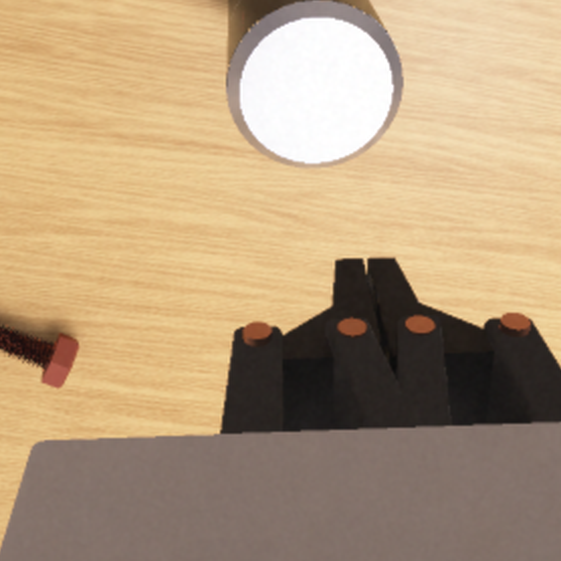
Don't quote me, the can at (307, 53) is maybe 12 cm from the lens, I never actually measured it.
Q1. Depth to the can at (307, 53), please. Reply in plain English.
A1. Along the camera's viewing axis, the can at (307, 53) is 23.8 cm out.

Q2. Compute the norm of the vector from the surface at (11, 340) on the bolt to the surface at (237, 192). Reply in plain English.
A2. The surface at (11, 340) on the bolt and the surface at (237, 192) are 13.9 cm apart.

